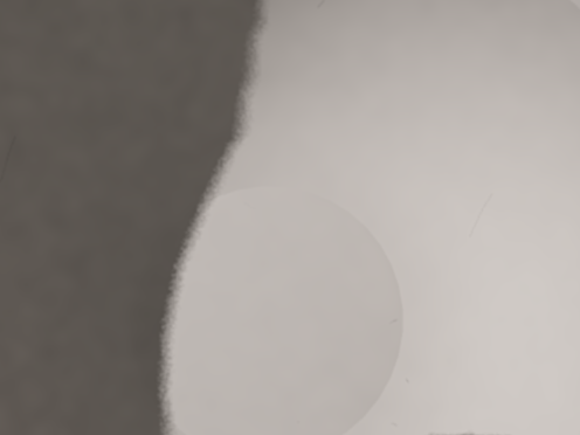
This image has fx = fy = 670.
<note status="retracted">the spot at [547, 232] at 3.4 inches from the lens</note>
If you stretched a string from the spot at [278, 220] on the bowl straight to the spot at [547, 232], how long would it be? I'd say 2.5 inches.
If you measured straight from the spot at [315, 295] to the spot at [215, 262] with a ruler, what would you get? roughly 1 inch
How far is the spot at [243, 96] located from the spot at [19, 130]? Somewhere around 1.9 inches.
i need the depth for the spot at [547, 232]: The depth is 5.8 inches.
